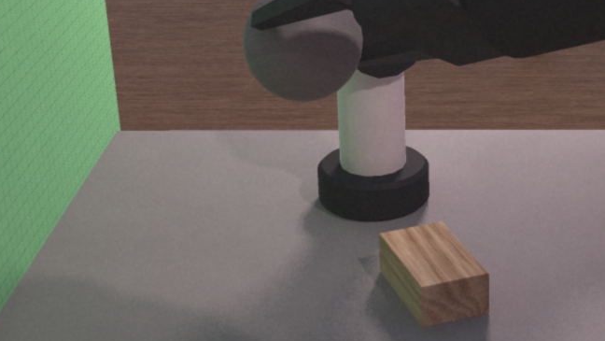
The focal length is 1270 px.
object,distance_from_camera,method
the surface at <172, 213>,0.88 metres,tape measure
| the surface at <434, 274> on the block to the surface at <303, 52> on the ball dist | 0.23 metres |
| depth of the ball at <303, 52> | 0.54 metres |
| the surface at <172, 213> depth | 0.88 metres |
